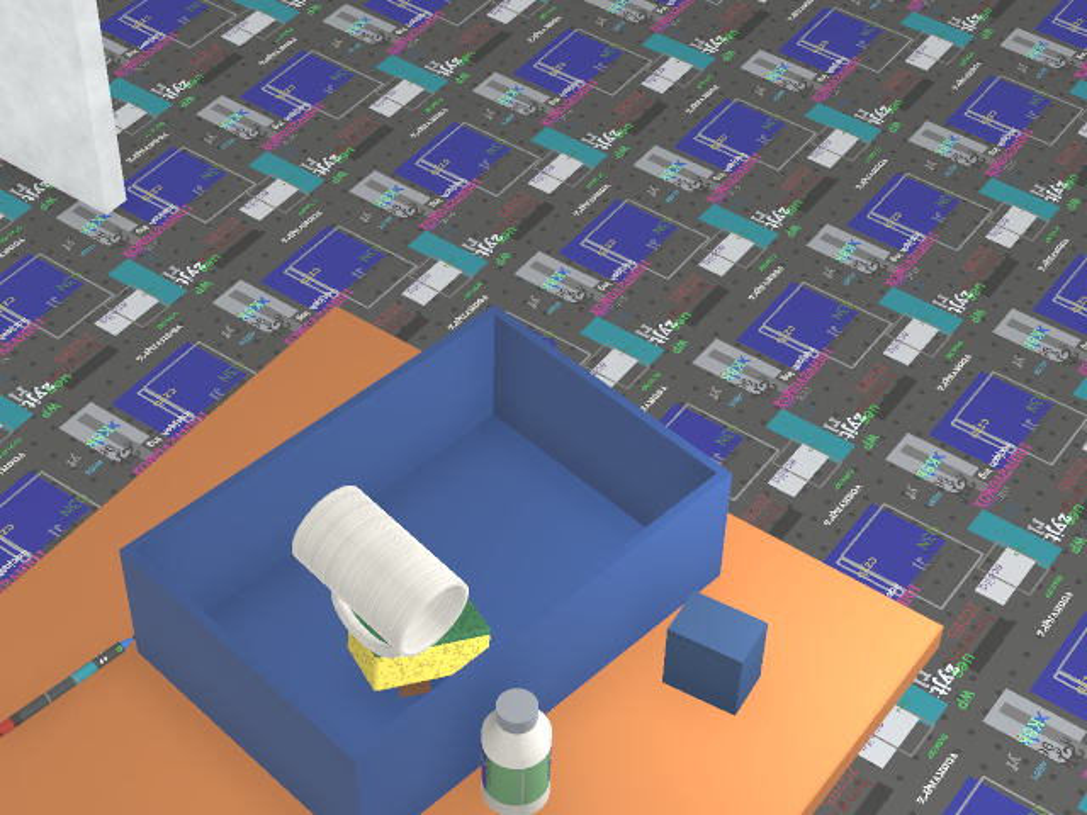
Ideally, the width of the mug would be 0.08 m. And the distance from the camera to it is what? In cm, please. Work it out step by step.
True size ~ 12.9 cm
Edge pixels: (306, 518), (440, 637)
Apparent size = sqrt((440 - 306)**2 + (637 - 518)**2) = 179 px
Focal length ~ 2210 px
Distance from the camera = focal length * true size / apparent size = 2210 * 12.9 / 179 = 159.3 cm
